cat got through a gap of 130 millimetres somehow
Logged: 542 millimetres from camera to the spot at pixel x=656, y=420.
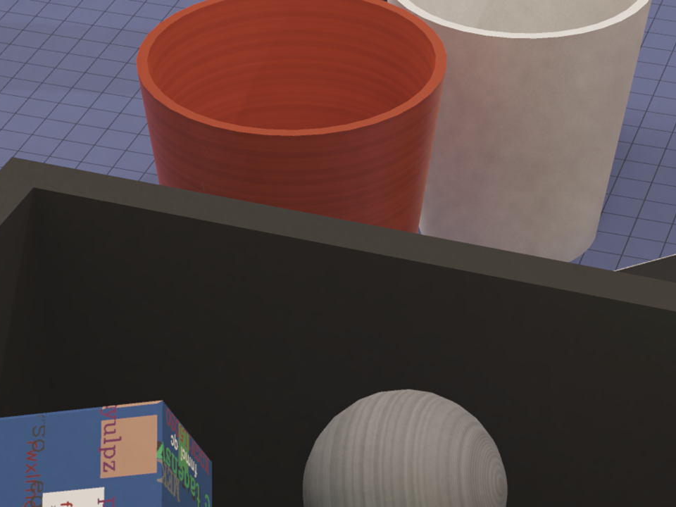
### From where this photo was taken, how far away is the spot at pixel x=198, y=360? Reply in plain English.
579 millimetres.

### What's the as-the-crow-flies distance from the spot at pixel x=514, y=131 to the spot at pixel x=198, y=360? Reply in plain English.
It comes to 175 millimetres.

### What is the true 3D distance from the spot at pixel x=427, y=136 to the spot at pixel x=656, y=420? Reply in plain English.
Straight line: 141 millimetres.

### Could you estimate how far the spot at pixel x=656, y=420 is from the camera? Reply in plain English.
542 millimetres.

